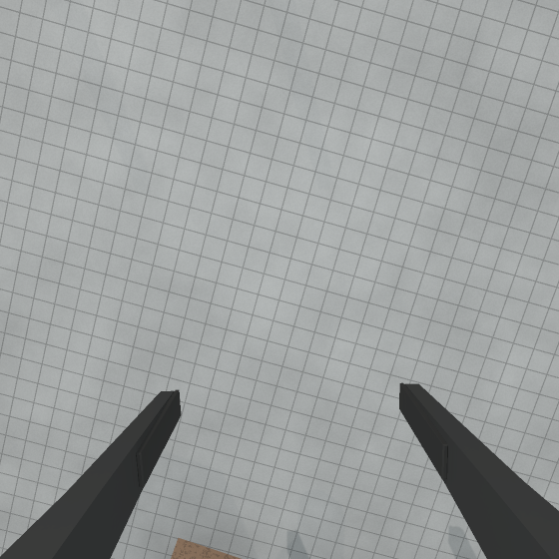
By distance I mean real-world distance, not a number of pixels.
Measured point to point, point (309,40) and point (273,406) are 19.6 cm apart.
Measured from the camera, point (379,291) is 21.8 cm away.
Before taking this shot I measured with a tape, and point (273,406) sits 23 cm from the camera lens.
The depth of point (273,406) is 23 cm.
